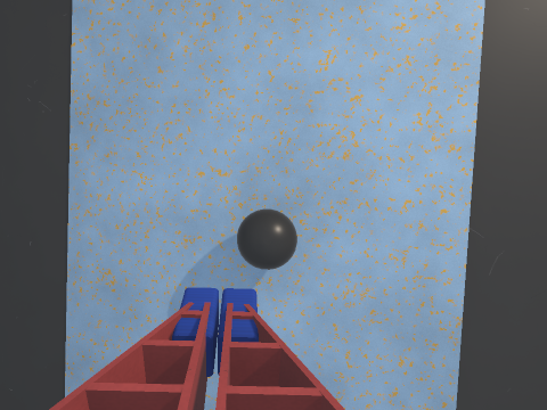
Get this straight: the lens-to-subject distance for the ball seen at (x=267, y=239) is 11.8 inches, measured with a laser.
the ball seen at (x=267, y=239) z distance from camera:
11.8 inches
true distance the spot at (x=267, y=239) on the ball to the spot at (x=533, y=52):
11.7 inches
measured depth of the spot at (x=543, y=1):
13 inches
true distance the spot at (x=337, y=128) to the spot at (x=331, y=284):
6.2 inches
